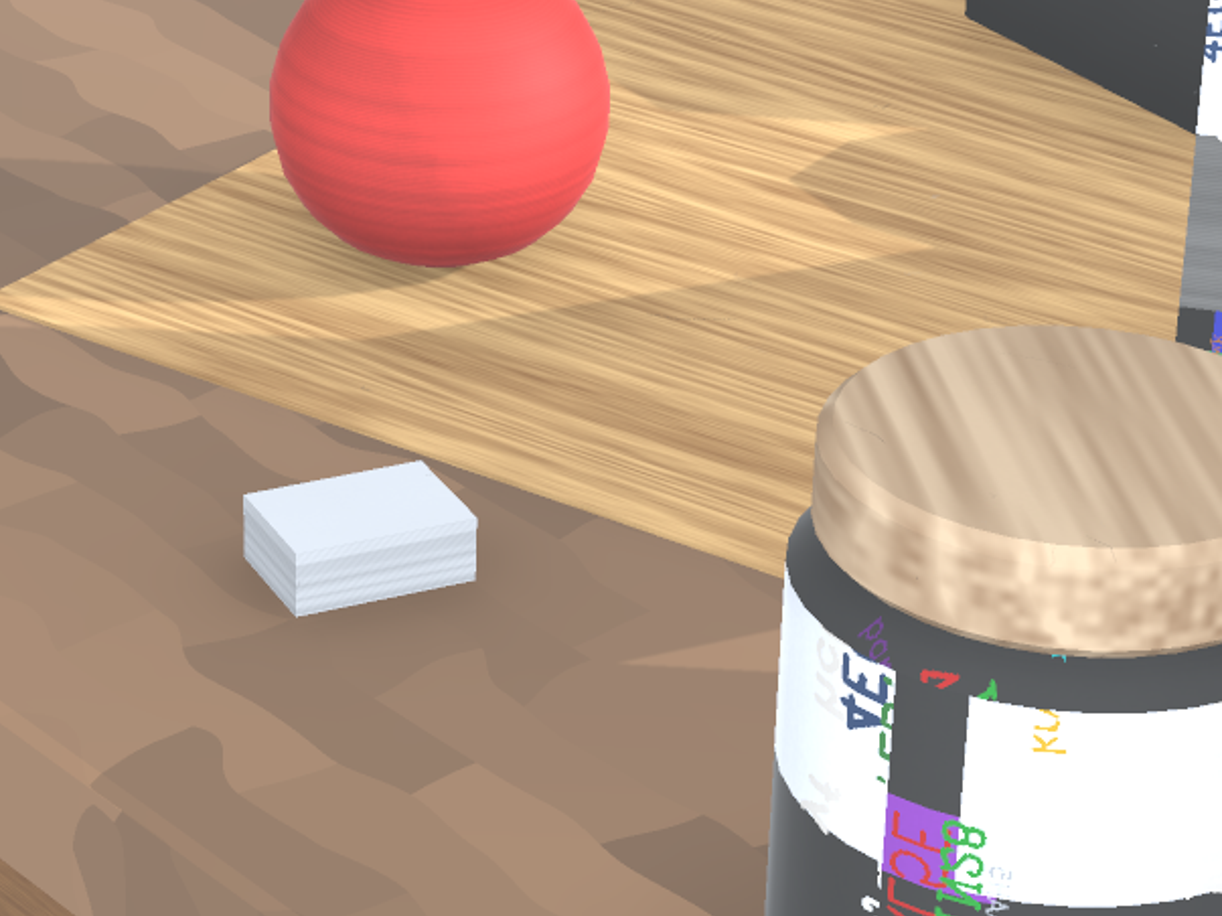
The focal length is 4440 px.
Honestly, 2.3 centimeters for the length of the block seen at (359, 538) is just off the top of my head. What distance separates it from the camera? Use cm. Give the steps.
Actual size ≈ 3.7 cm
Endpoints: (248, 559), (473, 516)
Apparent size = sqrt((473 - 248)^2 + (559 - 516)^2) = 229 px
Depth = focal length * actual size / apparent size = 4440 * 3.7 / 229 = 71.7 cm
